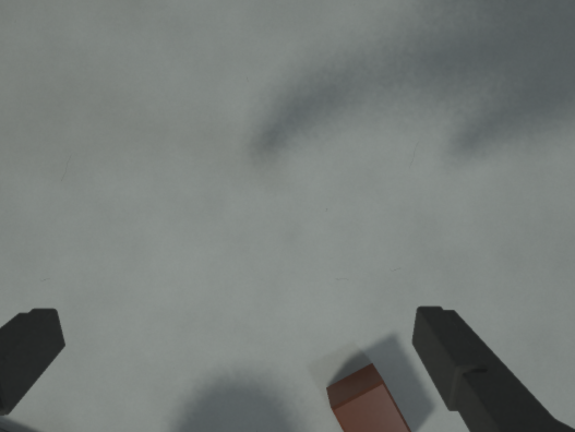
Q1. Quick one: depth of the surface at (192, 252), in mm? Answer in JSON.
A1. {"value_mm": 200}

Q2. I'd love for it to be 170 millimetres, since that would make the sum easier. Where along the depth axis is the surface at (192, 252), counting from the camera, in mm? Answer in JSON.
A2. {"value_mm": 200}

